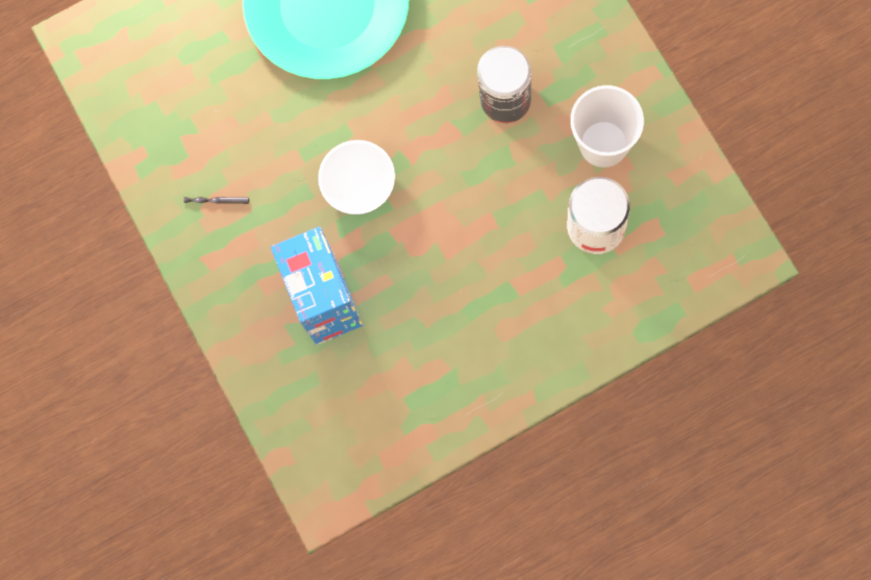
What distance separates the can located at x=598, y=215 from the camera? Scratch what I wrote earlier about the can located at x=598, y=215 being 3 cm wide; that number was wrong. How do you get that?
True size ≈ 7.2 cm
Endpoints: (568, 215), (627, 215)
Apparent size = 627 - 568 = 59 px
Focal length ≈ 1770 px
Depth = focal length · true size / apparent size = 1770 · 7.2 / 59 = 216.0 cm
